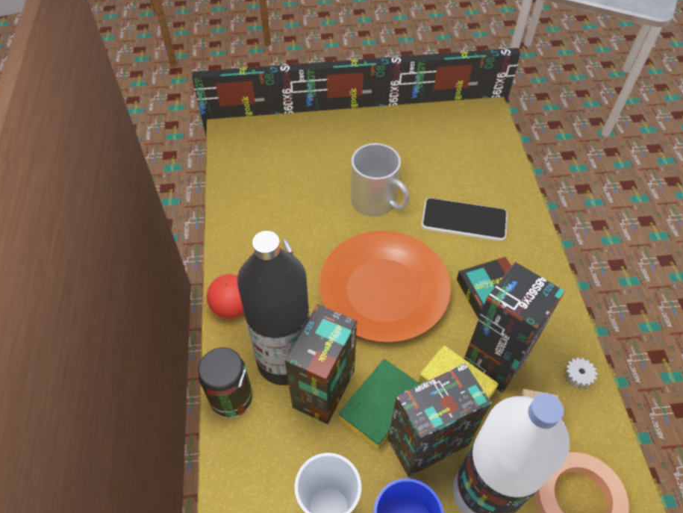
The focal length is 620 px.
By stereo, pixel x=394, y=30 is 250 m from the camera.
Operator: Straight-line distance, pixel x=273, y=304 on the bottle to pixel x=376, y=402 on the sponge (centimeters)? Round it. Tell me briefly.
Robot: The distance is about 26 centimetres.
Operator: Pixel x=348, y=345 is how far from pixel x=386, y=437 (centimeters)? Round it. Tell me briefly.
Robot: About 16 centimetres apart.
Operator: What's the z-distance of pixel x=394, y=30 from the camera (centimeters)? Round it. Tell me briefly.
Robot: 250 m can't be right. It looks like about 252 centimetres.
